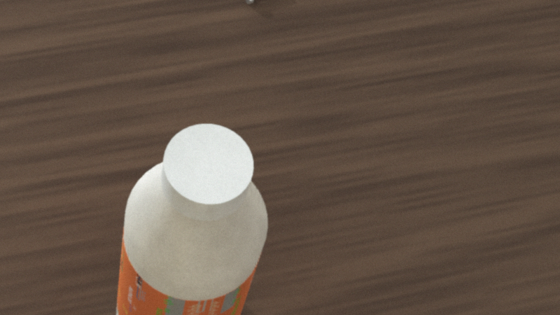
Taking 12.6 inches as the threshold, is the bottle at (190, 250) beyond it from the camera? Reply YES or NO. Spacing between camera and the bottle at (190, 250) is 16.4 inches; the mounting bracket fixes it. YES
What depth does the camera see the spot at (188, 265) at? 16.6 inches
